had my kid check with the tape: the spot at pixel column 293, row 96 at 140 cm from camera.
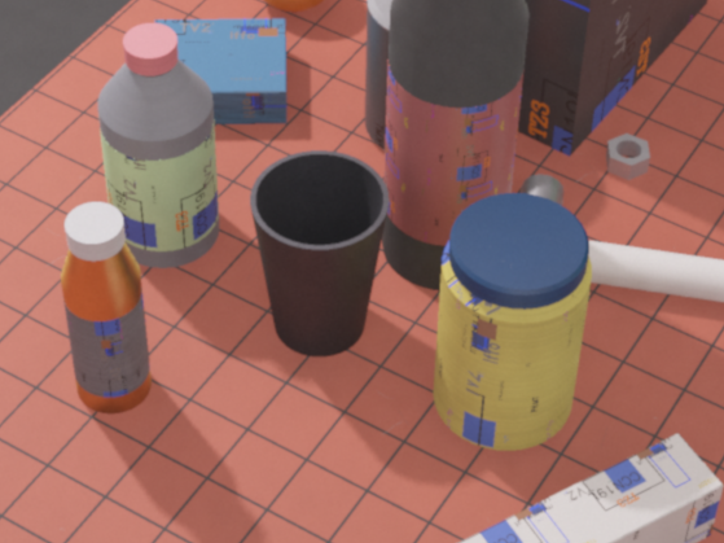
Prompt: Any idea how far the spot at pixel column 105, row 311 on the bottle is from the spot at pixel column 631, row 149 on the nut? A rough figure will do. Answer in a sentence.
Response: The Euclidean distance from the spot at pixel column 105, row 311 on the bottle to the spot at pixel column 631, row 149 on the nut measures 43 cm.

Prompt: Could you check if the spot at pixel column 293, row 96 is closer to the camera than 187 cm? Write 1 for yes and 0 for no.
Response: 1

